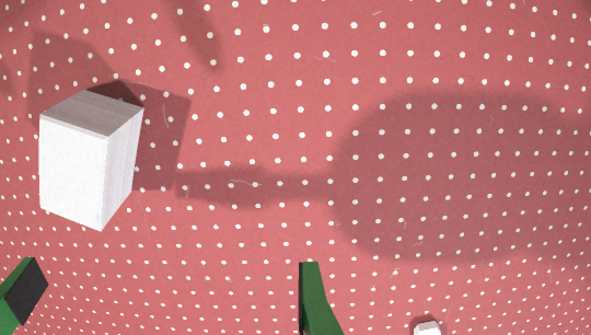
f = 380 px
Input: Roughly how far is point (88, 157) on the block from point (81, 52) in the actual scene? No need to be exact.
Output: approx 6 centimeters
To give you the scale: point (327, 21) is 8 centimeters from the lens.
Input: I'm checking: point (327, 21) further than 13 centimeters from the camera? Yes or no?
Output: No.
